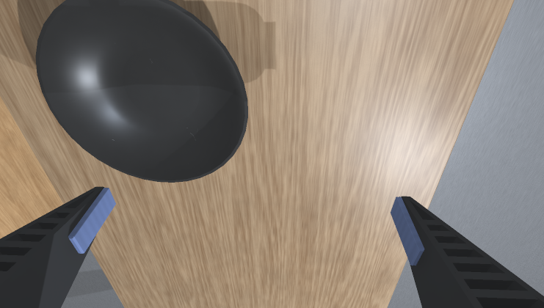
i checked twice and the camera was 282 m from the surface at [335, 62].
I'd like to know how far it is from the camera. 282 m can't be right. It looks like about 282 mm.
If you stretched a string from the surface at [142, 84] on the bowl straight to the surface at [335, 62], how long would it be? 199 mm.
